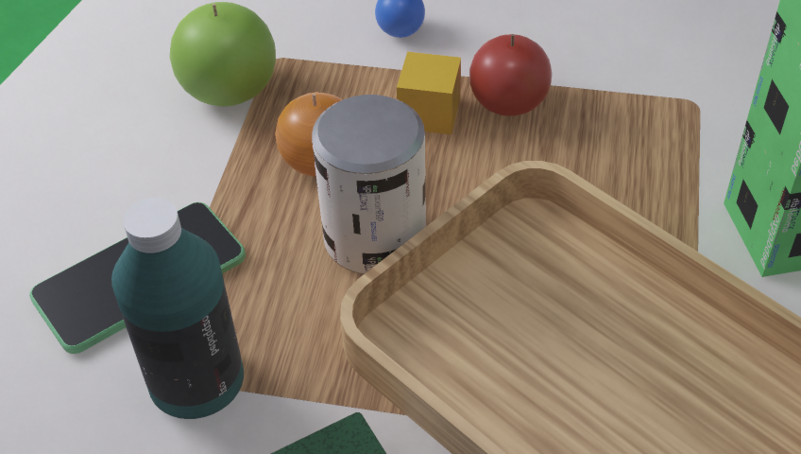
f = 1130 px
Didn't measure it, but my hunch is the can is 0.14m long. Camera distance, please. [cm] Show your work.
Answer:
True size ≈ 11.3 cm
Edge pixels: (363, 94), (382, 259)
Size in pixels = sqrt((382 - 363)^2 + (259 - 94)^2) = 166 px
Depth = focal length * true size / size in pixels = 1130 * 11.3 / 166 = 76.9 cm
